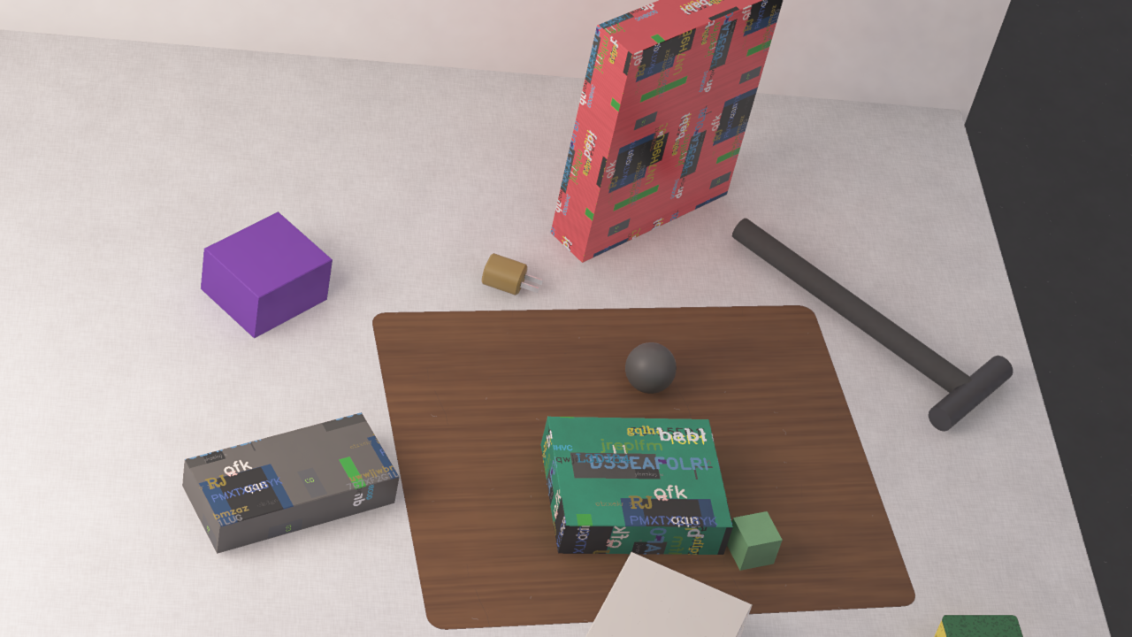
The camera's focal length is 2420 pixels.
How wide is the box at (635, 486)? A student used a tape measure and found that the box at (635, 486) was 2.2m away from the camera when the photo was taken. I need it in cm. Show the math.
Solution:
Depth = 220.0 cm, as given
Edge pixels: (547, 485), (722, 486)
Apparent span = √((722 - 547)² + (486 - 485)²) = 175 px
Actual span = depth × apparent span / focal length = 220.0 × 175 / 2420 = 15.9 cm
